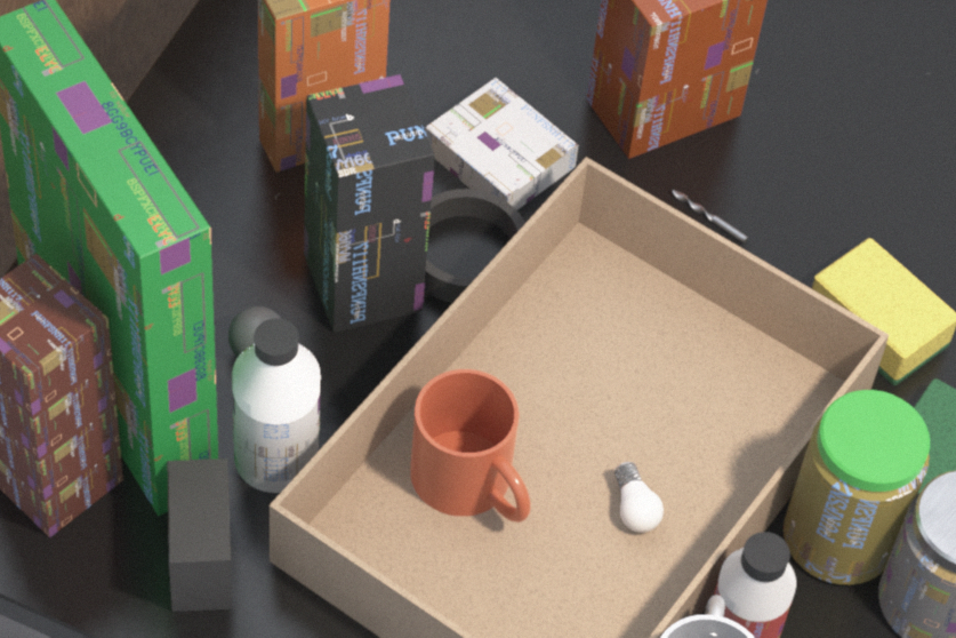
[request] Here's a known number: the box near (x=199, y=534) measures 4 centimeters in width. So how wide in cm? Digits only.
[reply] 4
